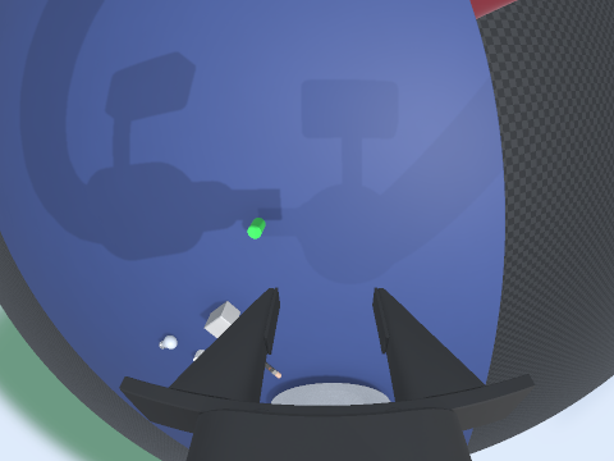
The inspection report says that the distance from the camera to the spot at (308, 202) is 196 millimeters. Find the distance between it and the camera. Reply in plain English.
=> 196 millimeters.
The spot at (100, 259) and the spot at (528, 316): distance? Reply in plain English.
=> 1569 millimeters
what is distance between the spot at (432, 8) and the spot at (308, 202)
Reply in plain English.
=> I get 170 millimeters.
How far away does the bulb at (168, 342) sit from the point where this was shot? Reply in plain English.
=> The camera is 260 millimeters from the bulb at (168, 342).
